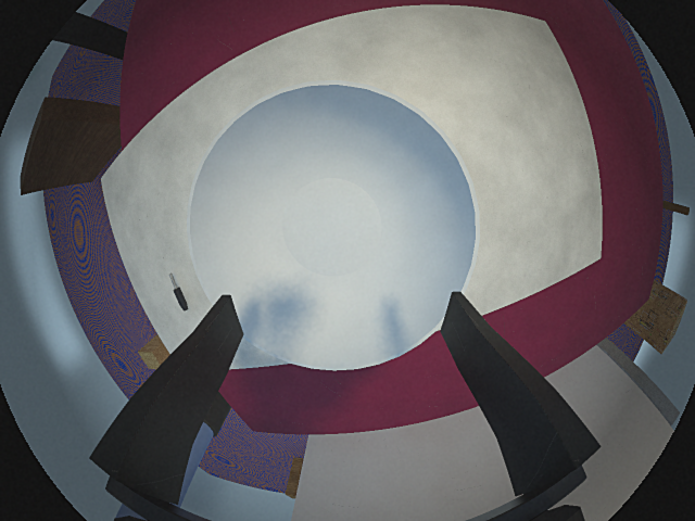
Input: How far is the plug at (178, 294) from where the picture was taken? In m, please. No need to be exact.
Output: 0.2 metres
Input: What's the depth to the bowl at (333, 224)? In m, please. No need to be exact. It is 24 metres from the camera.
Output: That 24 metres doesn't fit this picture. I'd estimate 0.17 metres.
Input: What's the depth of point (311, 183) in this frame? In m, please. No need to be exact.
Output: 0.16 metres
